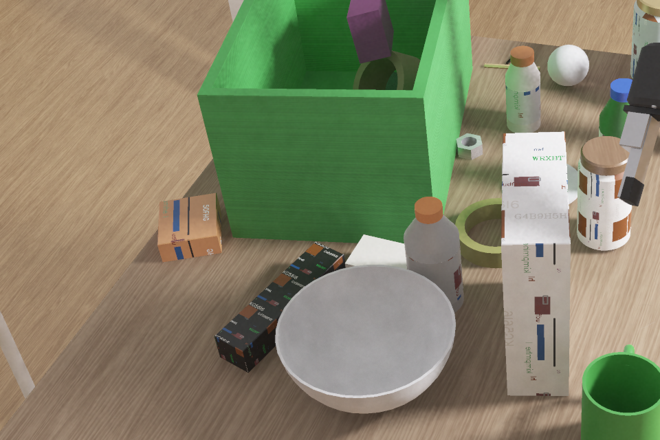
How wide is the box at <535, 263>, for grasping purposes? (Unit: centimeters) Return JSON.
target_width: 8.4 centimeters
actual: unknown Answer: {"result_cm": 6.2}
